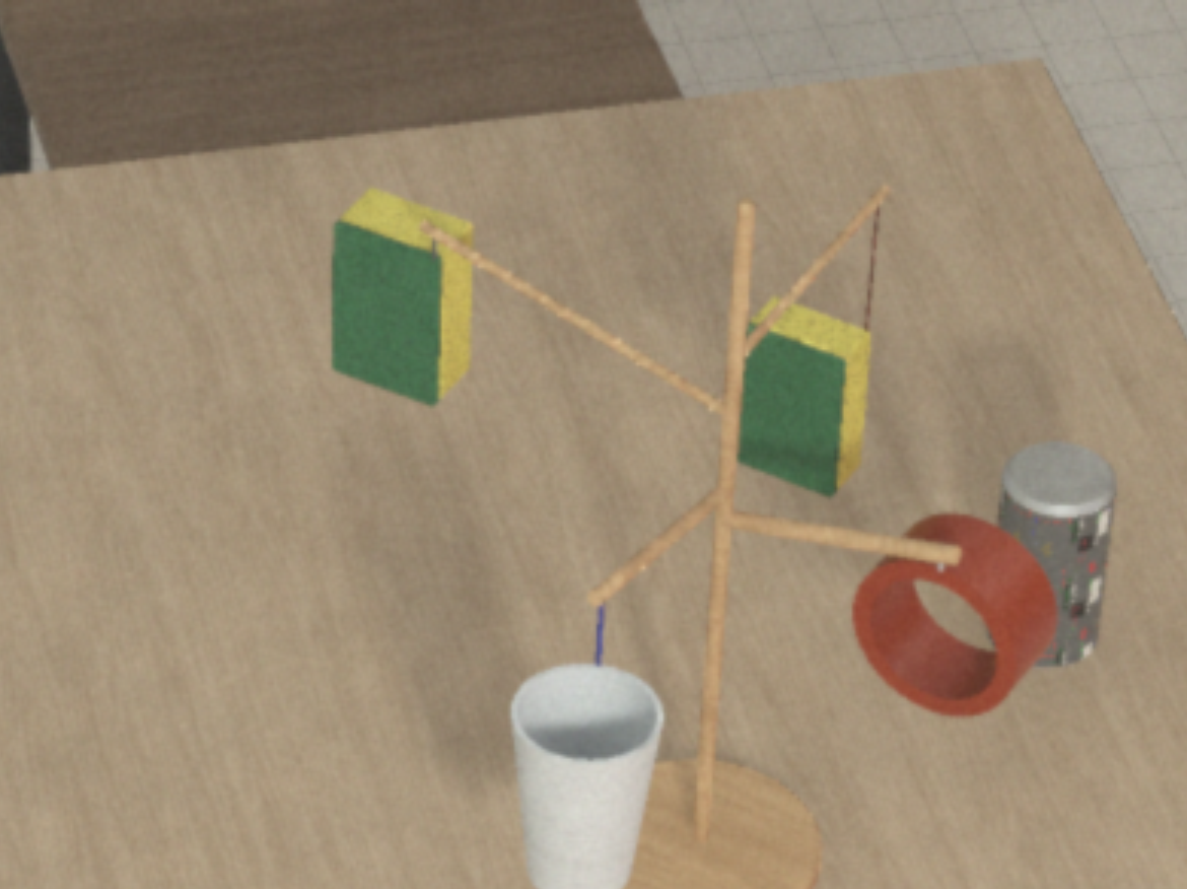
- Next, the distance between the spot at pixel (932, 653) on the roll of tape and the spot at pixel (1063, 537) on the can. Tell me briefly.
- They're about 0.23 m apart.
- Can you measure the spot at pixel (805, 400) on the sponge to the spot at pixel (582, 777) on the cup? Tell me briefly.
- They're about 0.34 m apart.
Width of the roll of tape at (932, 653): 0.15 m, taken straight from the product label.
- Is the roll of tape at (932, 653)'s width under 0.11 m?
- No.
